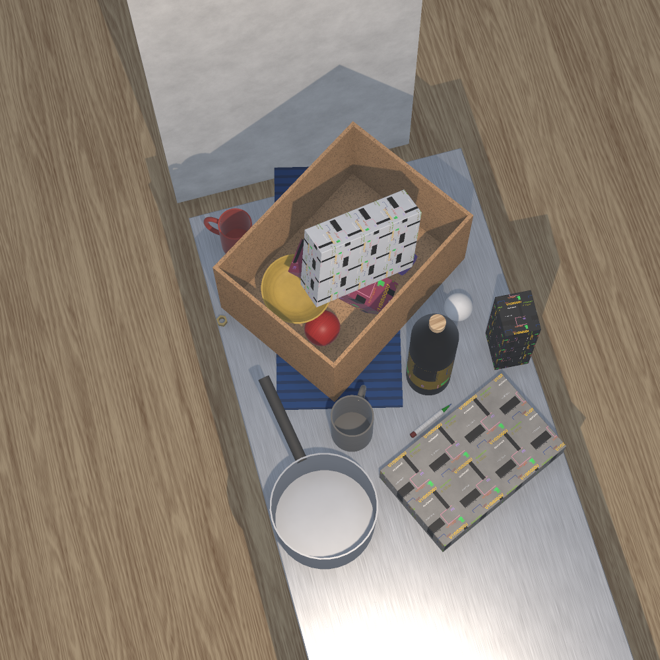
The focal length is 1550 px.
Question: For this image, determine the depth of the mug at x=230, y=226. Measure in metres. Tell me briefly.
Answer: 3.13 m or so.

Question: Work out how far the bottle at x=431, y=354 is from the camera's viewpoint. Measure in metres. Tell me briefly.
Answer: Roughly 2.81 m from the viewpoint.

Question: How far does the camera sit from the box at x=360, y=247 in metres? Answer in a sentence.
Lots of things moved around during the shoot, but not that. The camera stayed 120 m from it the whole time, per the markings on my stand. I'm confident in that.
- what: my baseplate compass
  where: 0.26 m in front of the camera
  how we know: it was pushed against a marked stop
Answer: That 120 m doesn't fit this picture. I'd estimate 2.81 m.

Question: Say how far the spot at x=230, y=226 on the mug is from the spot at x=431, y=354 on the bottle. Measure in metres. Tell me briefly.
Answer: 0.56 m

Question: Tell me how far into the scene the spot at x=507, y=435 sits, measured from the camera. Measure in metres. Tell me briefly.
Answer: About 2.95 m from the camera.

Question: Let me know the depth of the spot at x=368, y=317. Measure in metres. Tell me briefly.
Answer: 3.09 m.

